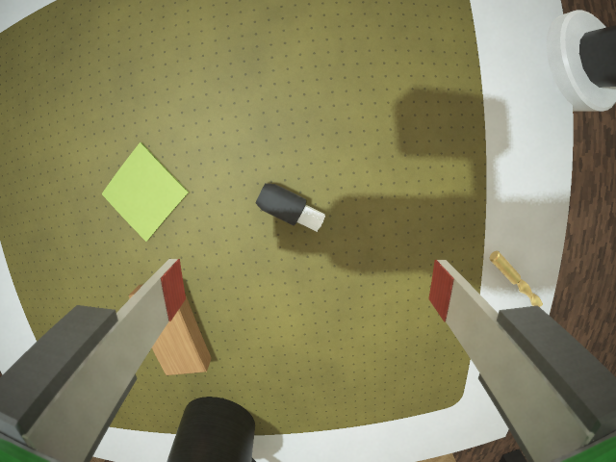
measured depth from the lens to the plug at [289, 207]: 20.3 centimetres
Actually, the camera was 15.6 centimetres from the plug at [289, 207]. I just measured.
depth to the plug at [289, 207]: 15.6 centimetres
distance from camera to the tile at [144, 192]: 16 centimetres
